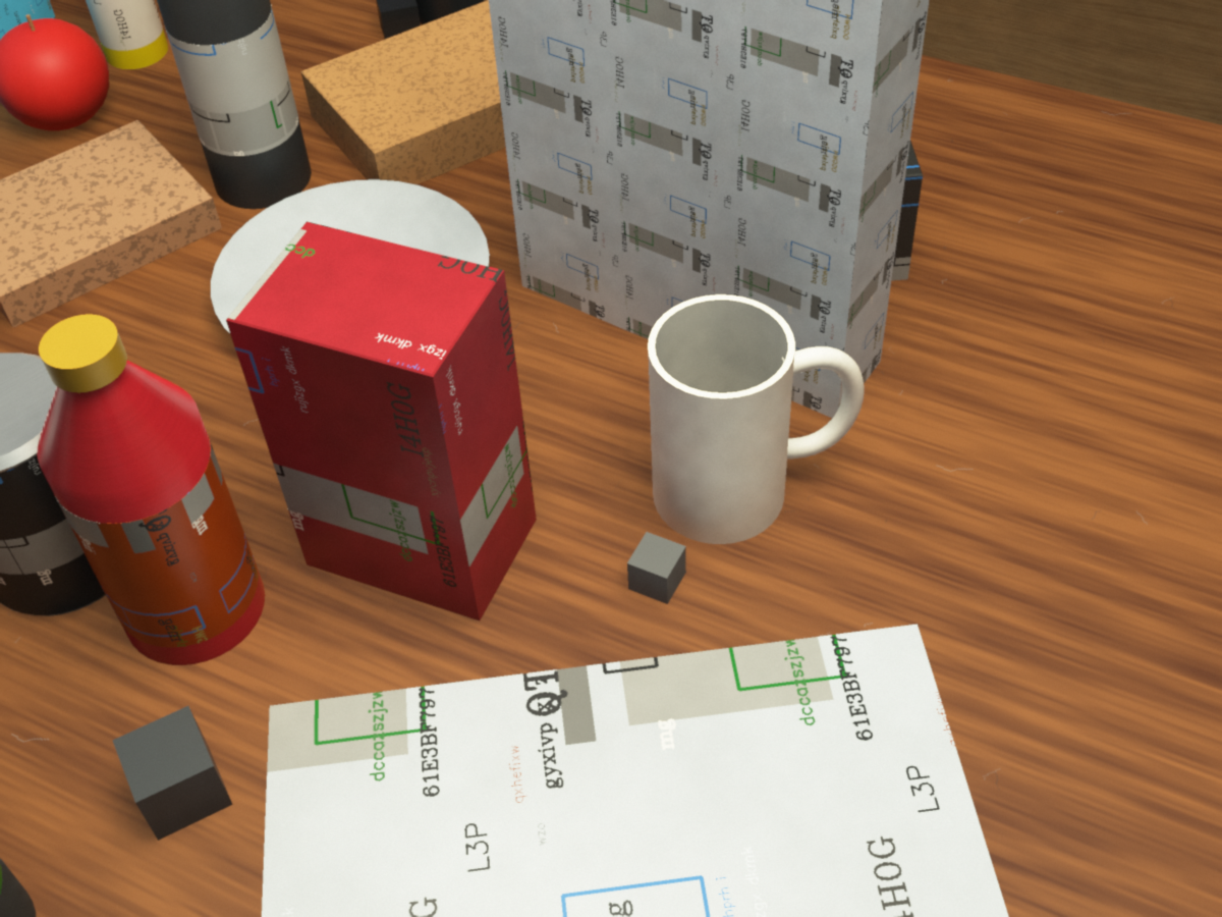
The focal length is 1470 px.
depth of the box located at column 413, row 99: 90.3 centimeters
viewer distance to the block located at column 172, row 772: 60.5 centimeters
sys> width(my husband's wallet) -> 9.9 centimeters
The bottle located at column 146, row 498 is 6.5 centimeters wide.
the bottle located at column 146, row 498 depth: 59.5 centimeters
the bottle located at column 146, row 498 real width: 6.5 centimeters
